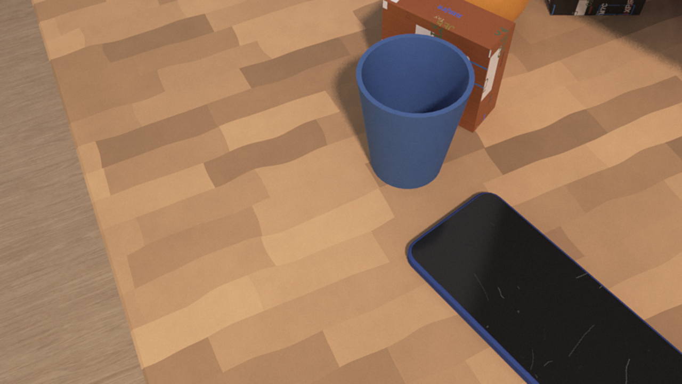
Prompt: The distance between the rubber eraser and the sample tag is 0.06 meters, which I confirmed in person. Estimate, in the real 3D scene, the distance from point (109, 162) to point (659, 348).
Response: roughly 0.354 meters

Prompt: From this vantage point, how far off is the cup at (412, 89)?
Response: roughly 0.423 meters

